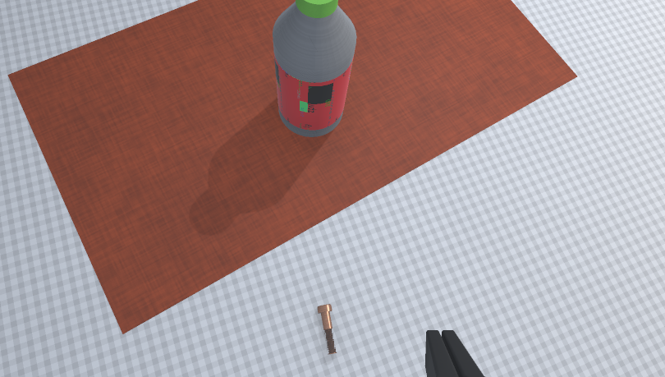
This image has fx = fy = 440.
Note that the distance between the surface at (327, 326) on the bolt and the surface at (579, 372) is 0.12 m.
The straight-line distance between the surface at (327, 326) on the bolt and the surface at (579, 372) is 0.12 m.
